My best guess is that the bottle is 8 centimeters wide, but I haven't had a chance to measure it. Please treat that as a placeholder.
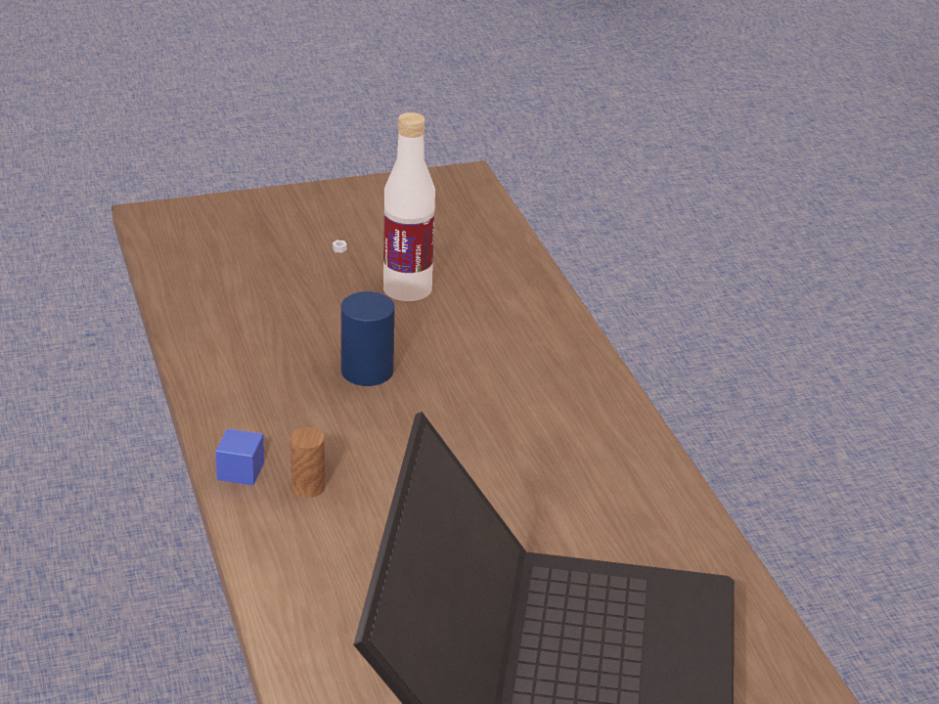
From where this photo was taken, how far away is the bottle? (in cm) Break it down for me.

Physical size ≈ 5.8 cm
Edges: (384, 206), (433, 207)
Apparent size = √((433 - 384)² + (207 - 206)²) = 49 px
Focal length ≈ 1690 px
Depth = focal length · physical size / apparent size = 1690 · 5.8 / 49 = 200.0 cm
